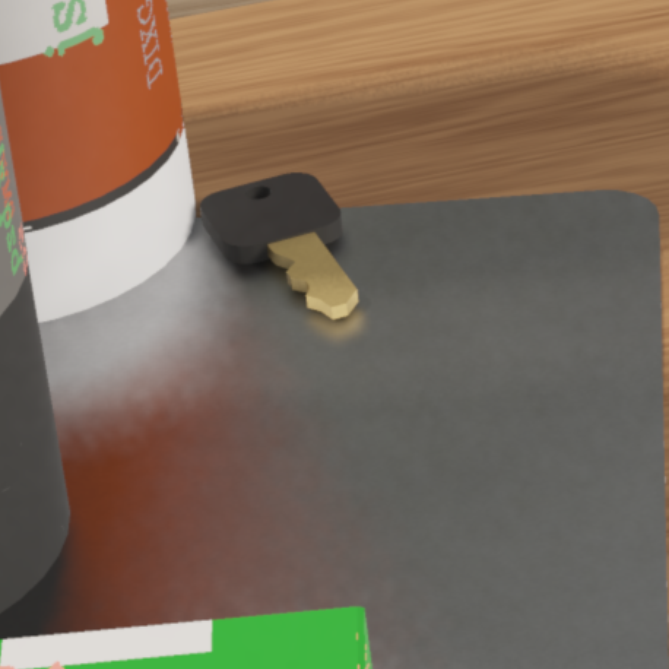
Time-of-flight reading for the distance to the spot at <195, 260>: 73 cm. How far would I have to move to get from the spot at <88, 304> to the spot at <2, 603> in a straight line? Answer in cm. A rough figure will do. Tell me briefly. The 3D distance between the spot at <88, 304> and the spot at <2, 603> comes to 9 cm.
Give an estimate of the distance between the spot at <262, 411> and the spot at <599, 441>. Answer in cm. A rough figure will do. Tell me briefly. Between the spot at <262, 411> and the spot at <599, 441>, the distance is 6 cm.
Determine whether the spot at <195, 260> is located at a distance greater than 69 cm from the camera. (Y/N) Y
